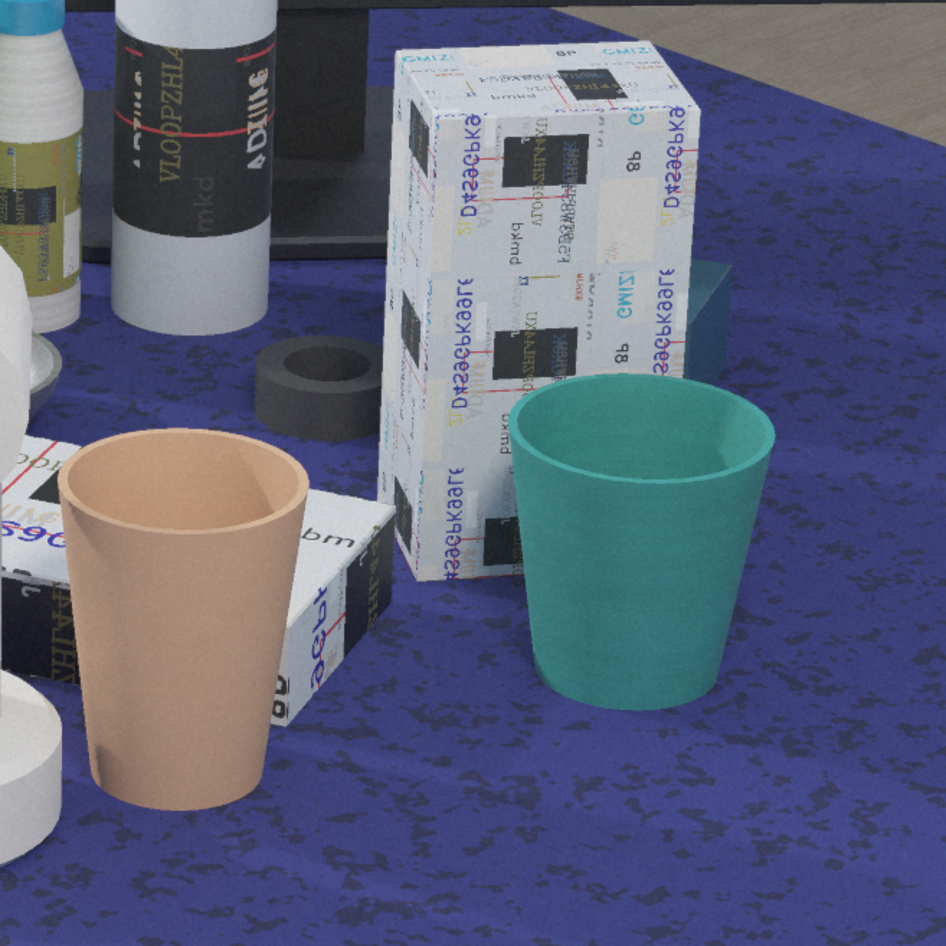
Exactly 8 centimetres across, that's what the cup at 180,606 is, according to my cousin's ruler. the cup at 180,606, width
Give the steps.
True span = 8.0 cm, as given
Answer: 8.0 cm
